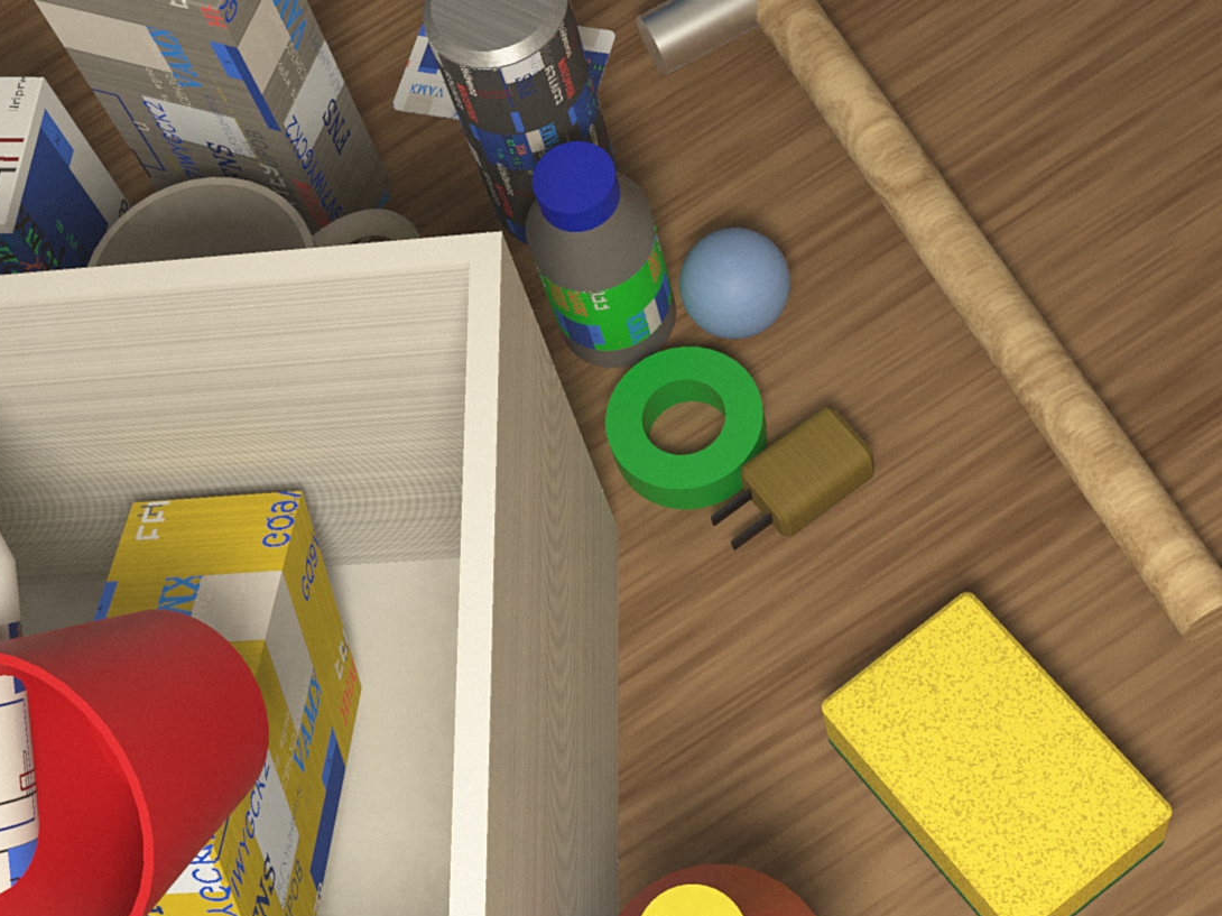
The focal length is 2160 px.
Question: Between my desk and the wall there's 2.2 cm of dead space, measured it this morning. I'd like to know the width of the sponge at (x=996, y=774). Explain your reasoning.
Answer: Distance from the camera ≈ 73.2 cm
Endpoints: (913, 841), (1074, 703)
Size in the image = √((1074 − 913)² + (841 − 703)²) = 212 px
Actual size = distance from the camera × size in the image / focal length = 73.2 × 212 / 2160 = 7.2 cm
